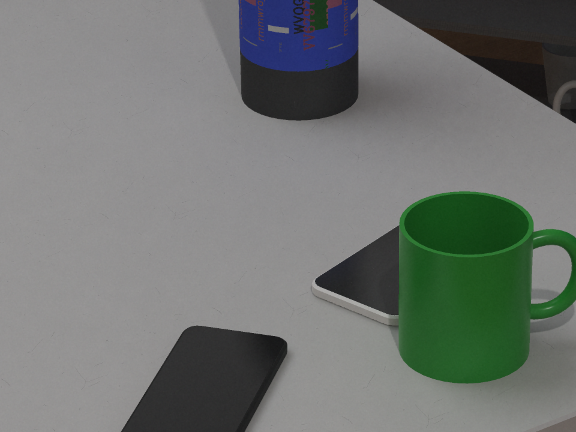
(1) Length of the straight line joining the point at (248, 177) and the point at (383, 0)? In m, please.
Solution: 1.49 meters.
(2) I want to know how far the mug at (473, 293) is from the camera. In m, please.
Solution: 1.5 meters.
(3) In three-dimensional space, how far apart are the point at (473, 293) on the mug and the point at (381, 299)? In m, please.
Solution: 0.12 meters.
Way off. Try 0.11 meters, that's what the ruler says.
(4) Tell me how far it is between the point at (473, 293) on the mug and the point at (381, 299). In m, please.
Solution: 0.11 meters.
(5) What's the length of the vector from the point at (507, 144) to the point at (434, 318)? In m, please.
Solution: 0.3 meters.
